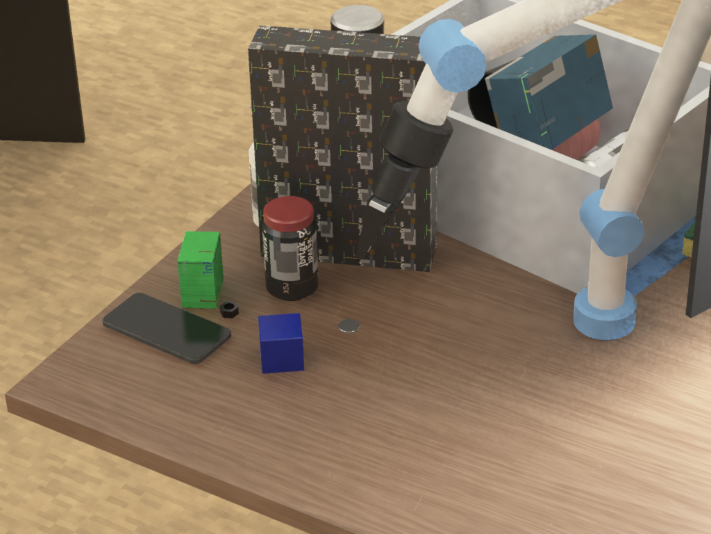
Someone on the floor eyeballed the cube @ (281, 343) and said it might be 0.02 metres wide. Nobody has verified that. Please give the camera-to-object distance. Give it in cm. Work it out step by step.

Physical size: about 4.7 cm
Edge pixels: (260, 344), (302, 341)
Apparent size = sqrt((302 - 260)^2 + (344 - 341)^2) = 42 px
Focal length: about 1790 px
Depth = focal length * physical size / apparent size = 1790 * 4.7 / 42 = 200.3 cm
